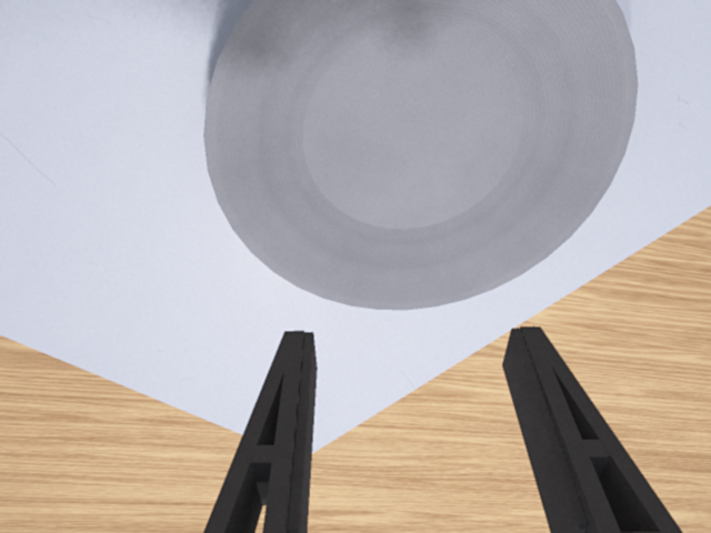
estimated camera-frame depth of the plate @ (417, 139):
203 millimetres
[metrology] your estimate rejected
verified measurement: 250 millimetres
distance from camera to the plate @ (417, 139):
250 millimetres
